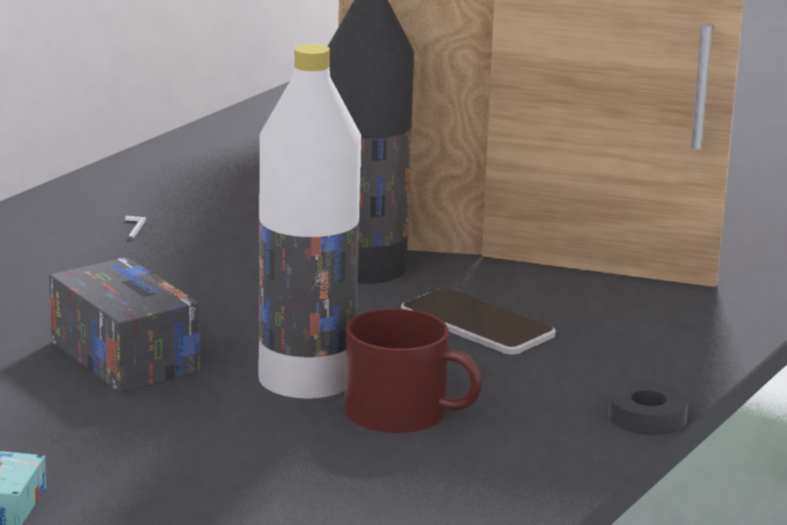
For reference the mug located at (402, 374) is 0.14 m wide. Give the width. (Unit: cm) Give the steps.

True size = 14.0 cm (from the question)
Answer: 14.0 cm
